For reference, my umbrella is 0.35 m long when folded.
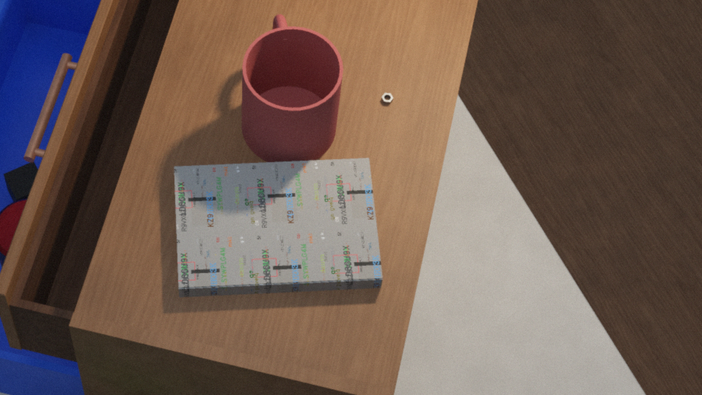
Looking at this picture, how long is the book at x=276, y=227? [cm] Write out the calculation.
Distance ~ 133.7 cm
Opposite edges: (176, 231), (376, 223)
Apparent size = sqrt((376 - 176)**2 + (231 - 223)**2) = 200 px
Focal length ~ 1490 px
Actual size = distance * apparent size / focal length = 133.7 * 200 / 1490 = 17.9 cm
